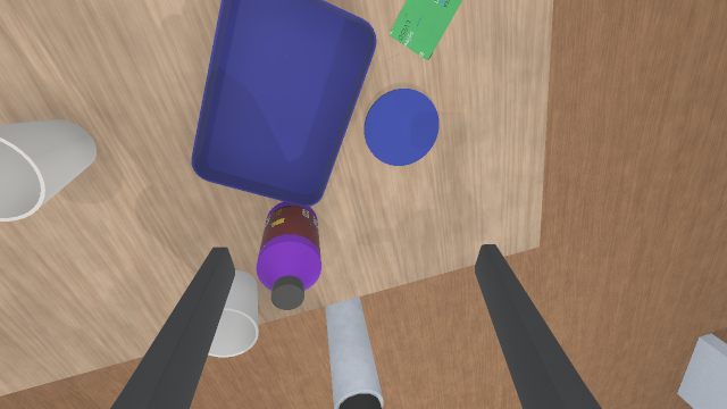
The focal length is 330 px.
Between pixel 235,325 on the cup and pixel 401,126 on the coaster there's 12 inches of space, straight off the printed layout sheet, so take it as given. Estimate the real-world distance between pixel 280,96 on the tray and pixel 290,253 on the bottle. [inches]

6.2

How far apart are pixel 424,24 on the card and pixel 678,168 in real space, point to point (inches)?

60.4

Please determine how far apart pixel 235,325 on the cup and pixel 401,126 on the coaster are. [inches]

12

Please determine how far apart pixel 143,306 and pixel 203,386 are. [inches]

47.7

